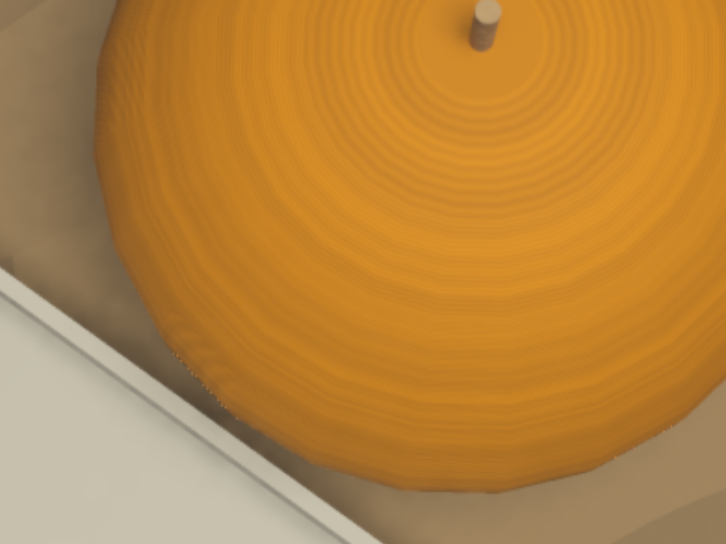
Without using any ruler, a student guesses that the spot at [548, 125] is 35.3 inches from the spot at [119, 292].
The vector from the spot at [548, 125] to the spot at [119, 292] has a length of 3.6 inches.
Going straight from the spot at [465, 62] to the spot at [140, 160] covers 1.5 inches.
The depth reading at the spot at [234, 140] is 9.3 inches.
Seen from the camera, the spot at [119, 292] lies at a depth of 12.1 inches.
